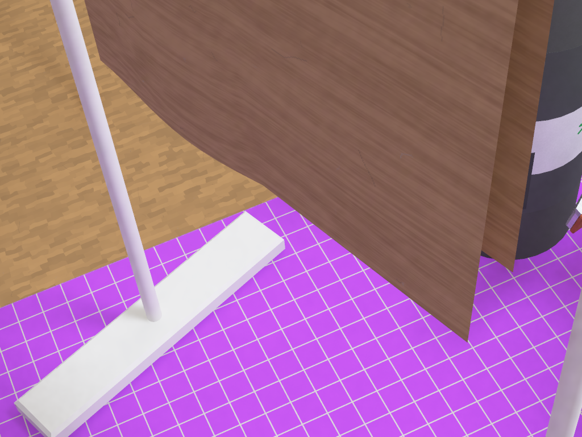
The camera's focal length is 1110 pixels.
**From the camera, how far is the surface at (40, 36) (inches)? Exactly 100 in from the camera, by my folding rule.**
100 in

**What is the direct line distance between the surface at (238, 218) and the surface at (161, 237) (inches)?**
56.4 in

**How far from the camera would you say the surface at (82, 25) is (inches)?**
100.5 in

